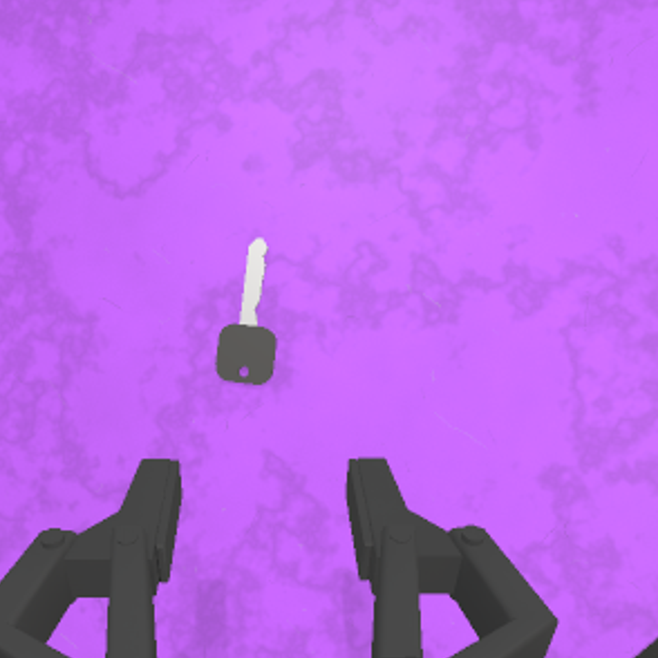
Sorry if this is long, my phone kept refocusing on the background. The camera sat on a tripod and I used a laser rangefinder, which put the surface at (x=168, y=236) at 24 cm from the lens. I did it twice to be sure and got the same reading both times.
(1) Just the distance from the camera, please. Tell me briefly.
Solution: 24 cm.
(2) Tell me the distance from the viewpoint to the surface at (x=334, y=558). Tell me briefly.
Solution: The camera is 22.7 cm from the surface at (x=334, y=558).
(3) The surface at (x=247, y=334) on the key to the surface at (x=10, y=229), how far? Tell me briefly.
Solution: 10.3 cm
